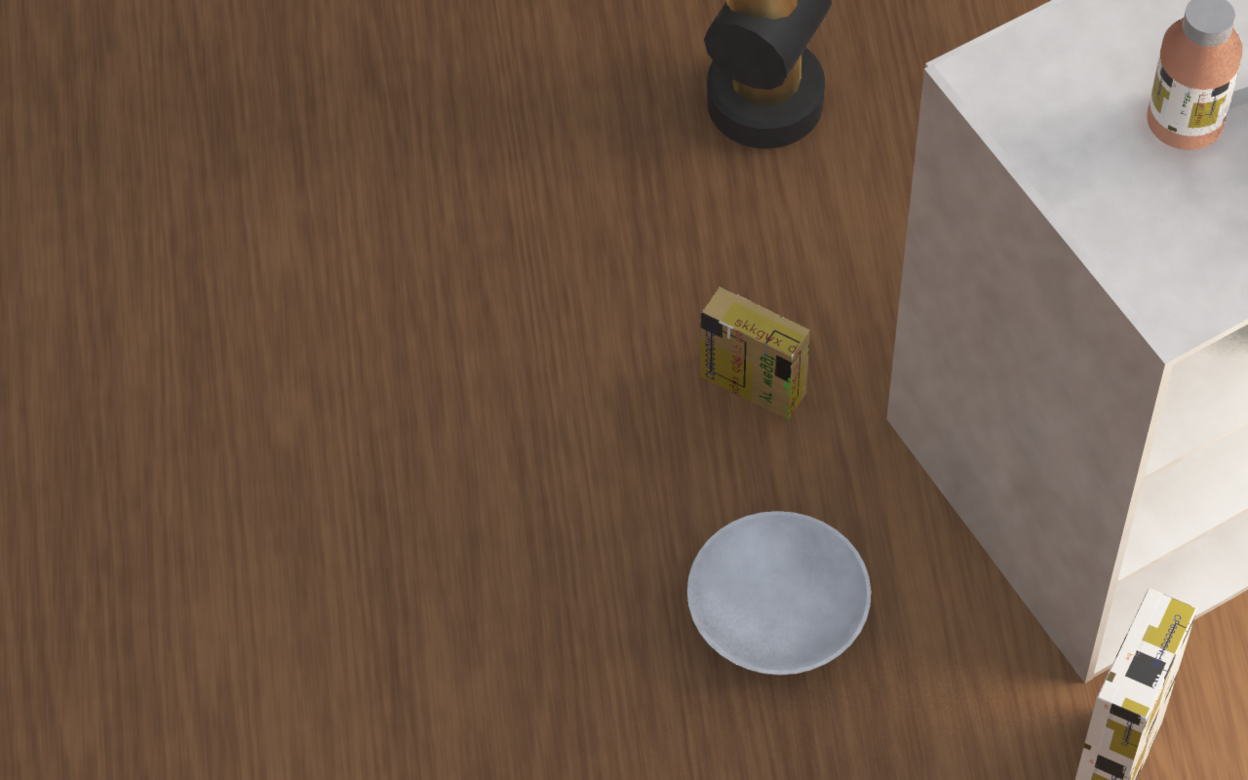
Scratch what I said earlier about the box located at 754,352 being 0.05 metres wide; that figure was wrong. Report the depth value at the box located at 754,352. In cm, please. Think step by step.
Actual size ~ 9.0 cm
Edges: (701, 326), (806, 378)
Size in pixels = sqrt((806 - 701)**2 + (378 - 326)**2) = 117 px
Focal length ~ 3070 px
Distance from the camera = focal length * actual size / size in pixels = 3070 * 9.0 / 117 = 236.2 cm
